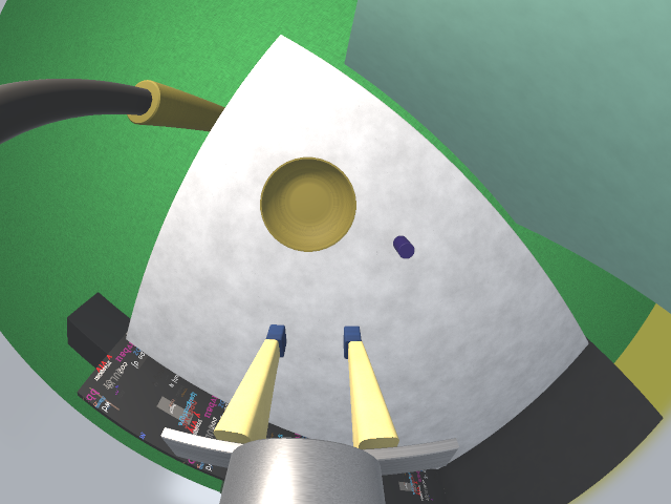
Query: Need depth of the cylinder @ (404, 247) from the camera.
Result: 46.5 centimeters
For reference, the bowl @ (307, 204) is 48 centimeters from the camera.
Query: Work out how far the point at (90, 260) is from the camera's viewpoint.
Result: 144.2 centimeters
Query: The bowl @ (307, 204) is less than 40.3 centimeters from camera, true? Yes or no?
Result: no
